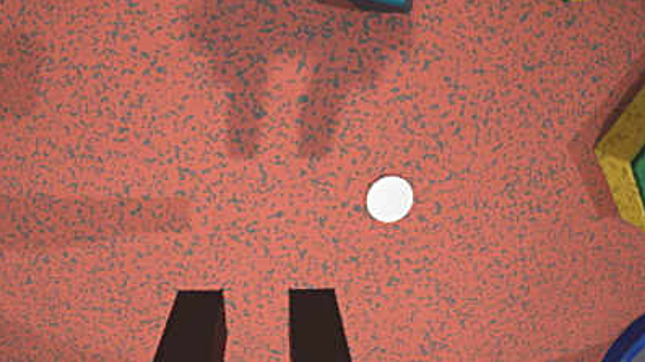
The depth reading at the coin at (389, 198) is 18.3 cm.
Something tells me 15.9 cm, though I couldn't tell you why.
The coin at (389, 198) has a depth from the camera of 18.3 cm.
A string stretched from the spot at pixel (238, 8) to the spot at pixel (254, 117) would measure 4.9 cm.
